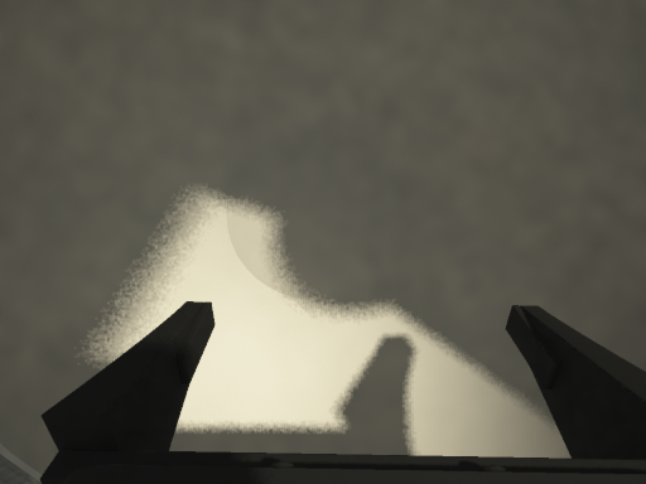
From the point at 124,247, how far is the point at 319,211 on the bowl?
74 mm
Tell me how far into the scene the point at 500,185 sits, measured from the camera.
127 mm
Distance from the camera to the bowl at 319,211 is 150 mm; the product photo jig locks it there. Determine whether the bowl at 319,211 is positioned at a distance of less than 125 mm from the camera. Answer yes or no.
no
